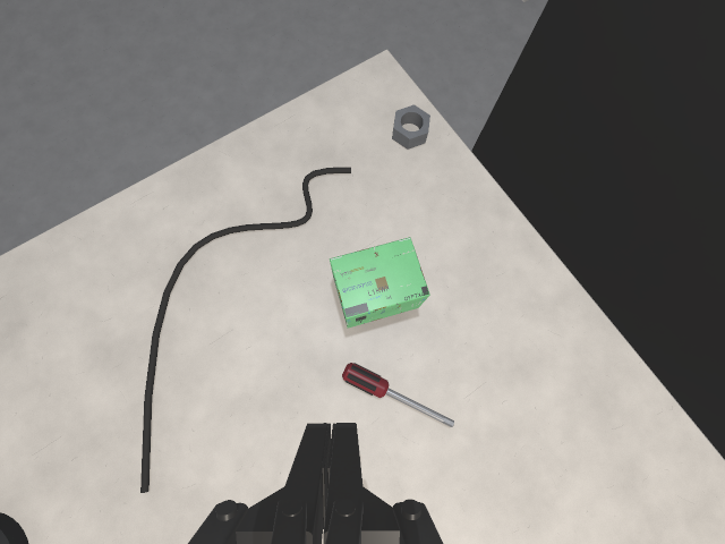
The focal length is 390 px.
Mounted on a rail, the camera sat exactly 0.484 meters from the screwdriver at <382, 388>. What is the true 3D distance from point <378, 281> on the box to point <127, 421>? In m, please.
0.362
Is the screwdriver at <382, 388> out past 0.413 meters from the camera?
yes
